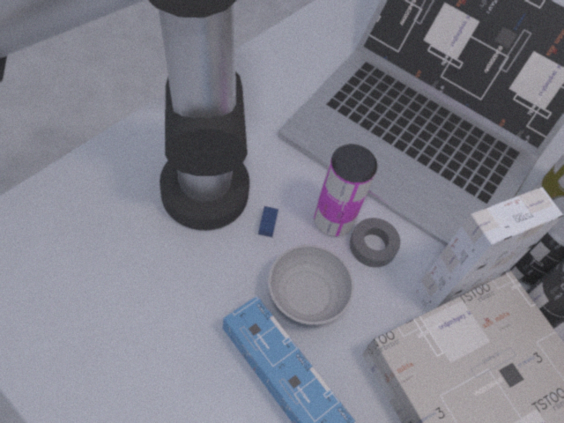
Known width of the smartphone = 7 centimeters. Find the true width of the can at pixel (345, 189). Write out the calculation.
Depth ≈ 70.3 cm
Edge pixels: (324, 181), (364, 198)
Span in the image = √((364 - 324)² + (198 - 181)²) = 43 px
Focal length ≈ 610 px
Real span = depth · span in the image / focal length = 70.3 · 43 / 610 = 5.0 cm
